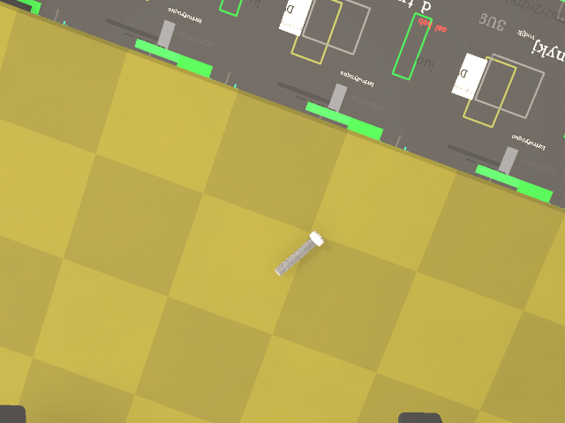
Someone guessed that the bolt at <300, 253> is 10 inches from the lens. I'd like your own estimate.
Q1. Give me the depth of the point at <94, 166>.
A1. roughly 13 inches

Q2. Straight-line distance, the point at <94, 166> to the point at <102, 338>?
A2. roughly 4 inches

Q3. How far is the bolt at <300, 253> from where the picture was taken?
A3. roughly 12 inches

